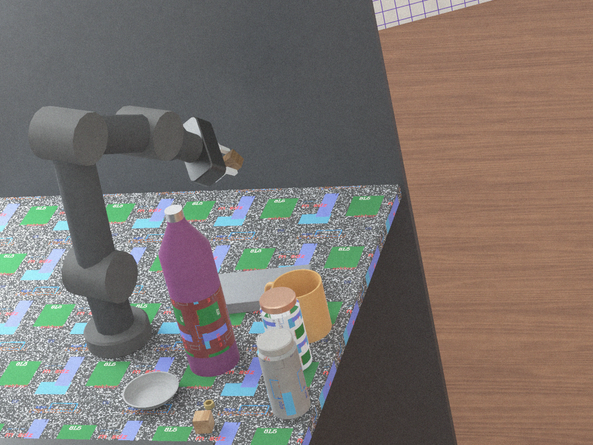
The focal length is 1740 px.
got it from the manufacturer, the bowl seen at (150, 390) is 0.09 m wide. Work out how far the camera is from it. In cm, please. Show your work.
Actual size = 9.0 cm (from the question)
Opposite edges: (123, 399), (178, 381)
Size in the image = sqrt((178 - 123)^2 + (399 - 381)^2) = 58 px
Distance = focal length * actual size / size in the image = 1740 * 9.0 / 58 = 270.0 cm
